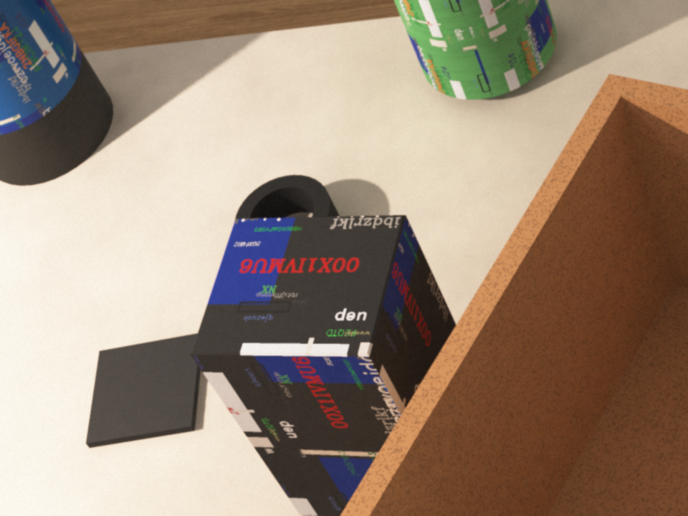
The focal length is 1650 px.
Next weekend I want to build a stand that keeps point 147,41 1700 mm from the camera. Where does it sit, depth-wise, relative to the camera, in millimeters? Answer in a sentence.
The z-distance from the camera to point 147,41 is 2175 mm.

